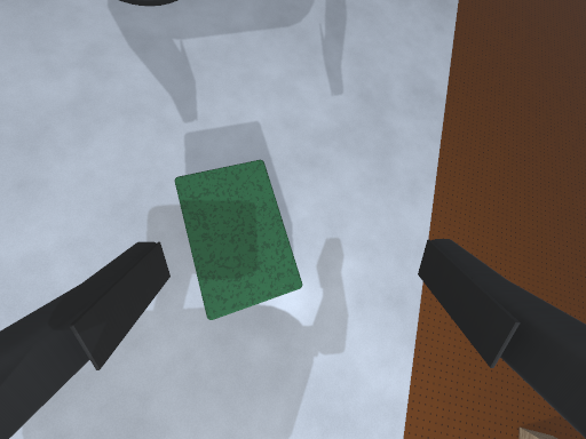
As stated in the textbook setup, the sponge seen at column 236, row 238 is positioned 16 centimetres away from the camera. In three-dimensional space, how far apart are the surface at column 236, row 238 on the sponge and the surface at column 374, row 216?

13.3 centimetres

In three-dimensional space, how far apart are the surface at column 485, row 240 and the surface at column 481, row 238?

3.6 centimetres

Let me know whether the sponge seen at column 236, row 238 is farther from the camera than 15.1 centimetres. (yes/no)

yes

